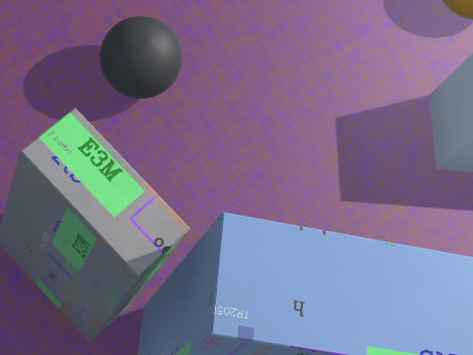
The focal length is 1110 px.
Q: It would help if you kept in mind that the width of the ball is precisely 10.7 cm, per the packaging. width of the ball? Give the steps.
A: True size ≈ 10.7 cm (your figure)
There's nothing to calculate: the width is 10.7 cm.
